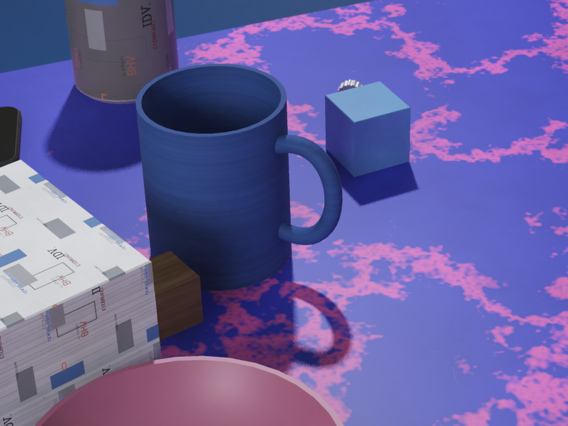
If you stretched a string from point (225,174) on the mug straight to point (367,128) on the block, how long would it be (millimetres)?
150 millimeters.
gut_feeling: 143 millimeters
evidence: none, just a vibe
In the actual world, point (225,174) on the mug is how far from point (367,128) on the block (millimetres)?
150 millimeters.
